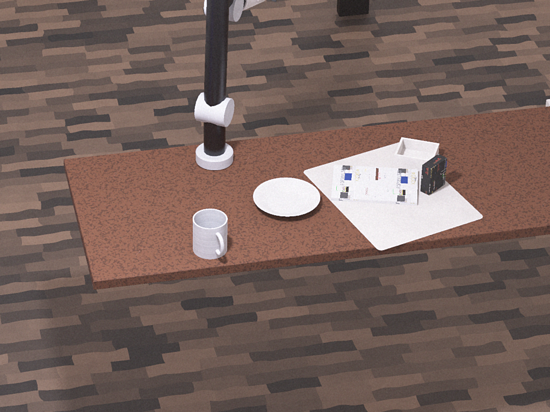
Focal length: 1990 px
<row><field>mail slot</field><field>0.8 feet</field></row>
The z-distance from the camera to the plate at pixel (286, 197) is 17.7 feet.
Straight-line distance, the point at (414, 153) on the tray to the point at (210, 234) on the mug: 2.5 feet.
